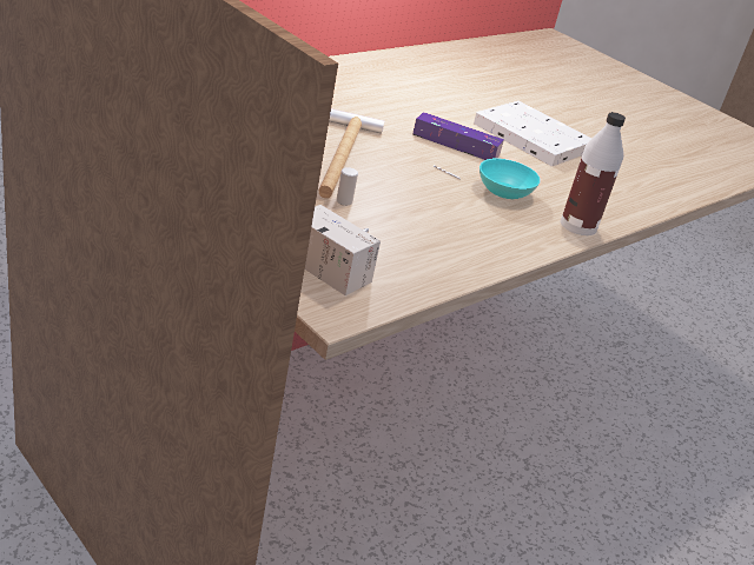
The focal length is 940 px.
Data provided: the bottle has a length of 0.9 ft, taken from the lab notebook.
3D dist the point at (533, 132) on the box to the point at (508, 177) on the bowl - 0.8 ft
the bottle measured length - 0.9 ft
